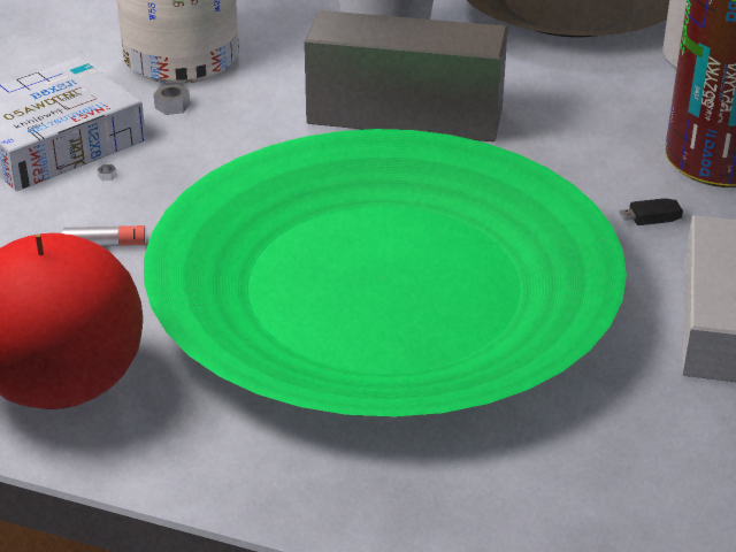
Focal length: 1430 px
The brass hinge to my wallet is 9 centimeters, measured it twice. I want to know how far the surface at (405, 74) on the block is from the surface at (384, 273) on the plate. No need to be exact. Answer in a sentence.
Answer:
The straight-line distance between the surface at (405, 74) on the block and the surface at (384, 273) on the plate is 15 centimeters.
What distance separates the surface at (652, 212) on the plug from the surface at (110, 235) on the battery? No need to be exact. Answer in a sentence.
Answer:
The distance from the surface at (652, 212) on the plug to the surface at (110, 235) on the battery is 30 centimeters.
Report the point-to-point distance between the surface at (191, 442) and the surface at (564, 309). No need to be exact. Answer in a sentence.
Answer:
The 3D distance between the surface at (191, 442) and the surface at (564, 309) comes to 20 centimeters.
